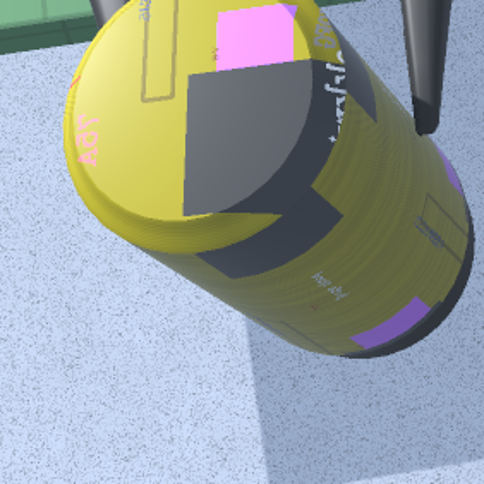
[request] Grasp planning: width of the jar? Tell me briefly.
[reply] Around 70 mm across.
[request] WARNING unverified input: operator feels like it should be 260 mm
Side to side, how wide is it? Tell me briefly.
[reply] About 70 mm.
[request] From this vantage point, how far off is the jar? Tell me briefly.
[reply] About 388 mm.
